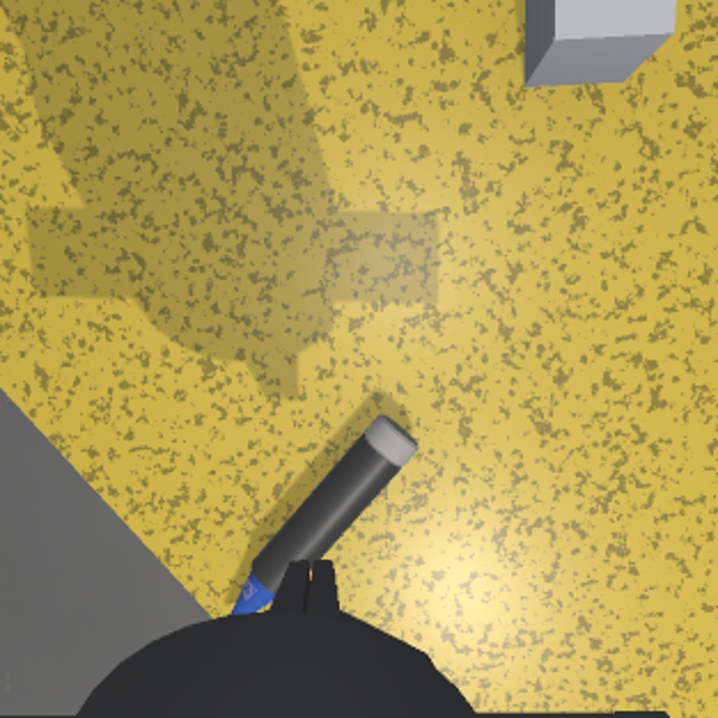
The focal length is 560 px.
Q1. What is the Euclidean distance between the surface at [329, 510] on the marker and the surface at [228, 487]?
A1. 4.1 cm

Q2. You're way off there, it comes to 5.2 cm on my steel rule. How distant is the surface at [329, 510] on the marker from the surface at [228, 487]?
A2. 5.2 cm

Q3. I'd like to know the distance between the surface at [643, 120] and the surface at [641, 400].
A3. 11.1 cm

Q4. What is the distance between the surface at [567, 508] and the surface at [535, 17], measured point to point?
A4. 19.2 cm

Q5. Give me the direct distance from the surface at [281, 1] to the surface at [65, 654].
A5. 30.4 cm

